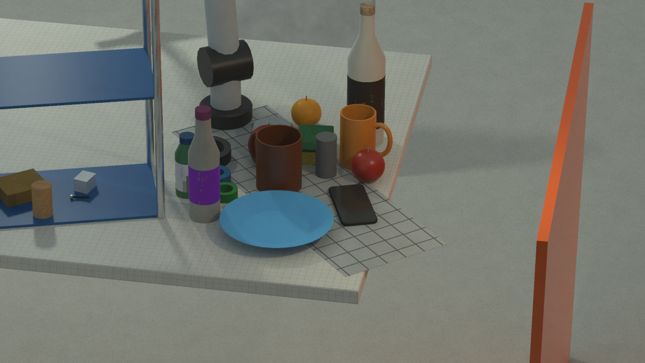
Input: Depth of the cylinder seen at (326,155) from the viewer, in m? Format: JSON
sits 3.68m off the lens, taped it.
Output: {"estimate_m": 3.68}
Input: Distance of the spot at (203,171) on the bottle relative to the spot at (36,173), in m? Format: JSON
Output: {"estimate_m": 0.28}
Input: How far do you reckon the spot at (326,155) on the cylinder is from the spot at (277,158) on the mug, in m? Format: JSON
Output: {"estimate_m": 0.09}
